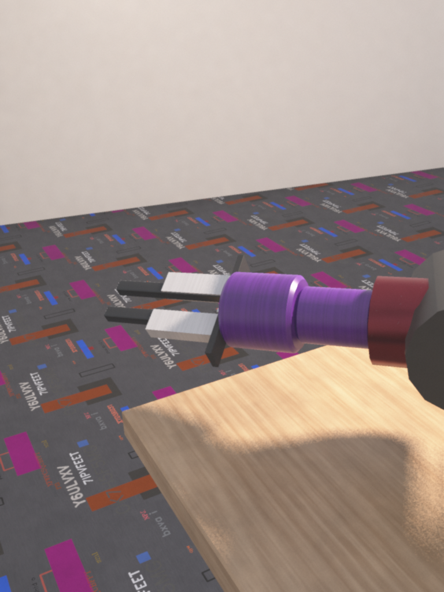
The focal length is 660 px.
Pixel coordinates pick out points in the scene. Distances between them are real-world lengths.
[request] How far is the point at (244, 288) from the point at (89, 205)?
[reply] Close to 264.9cm.
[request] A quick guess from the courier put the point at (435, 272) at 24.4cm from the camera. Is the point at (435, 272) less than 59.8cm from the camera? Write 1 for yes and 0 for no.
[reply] 1
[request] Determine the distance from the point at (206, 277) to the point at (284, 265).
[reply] Looks like 193.4cm.
